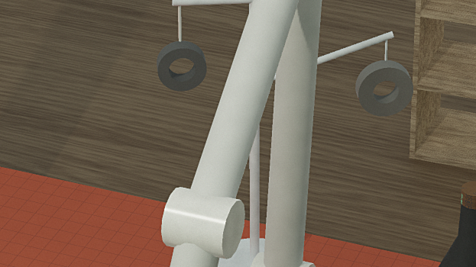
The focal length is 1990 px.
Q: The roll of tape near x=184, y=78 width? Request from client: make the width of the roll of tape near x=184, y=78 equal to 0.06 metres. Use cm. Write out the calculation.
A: Depth ≈ 237.4 cm
Edges: (157, 69), (205, 62)
Span in the image = √((205 - 157)² + (69 - 62)²) = 49 px
Physical span = depth × span in the image / focal length = 237.4 × 49 / 1990 = 5.8 cm
